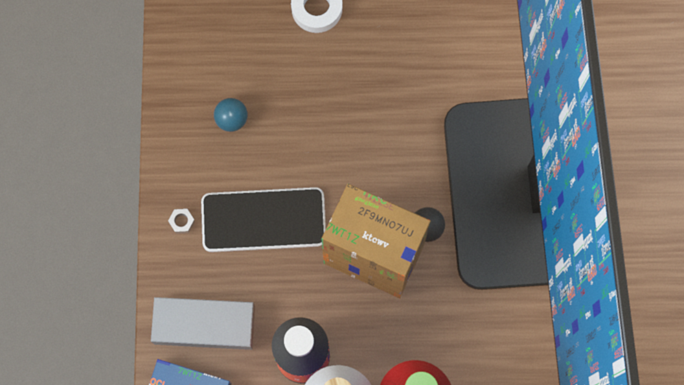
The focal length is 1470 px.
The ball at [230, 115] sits 1.7 m from the camera.
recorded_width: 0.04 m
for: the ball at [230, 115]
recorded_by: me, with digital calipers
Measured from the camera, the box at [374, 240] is 1.6 m away.
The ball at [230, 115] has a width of 0.04 m.
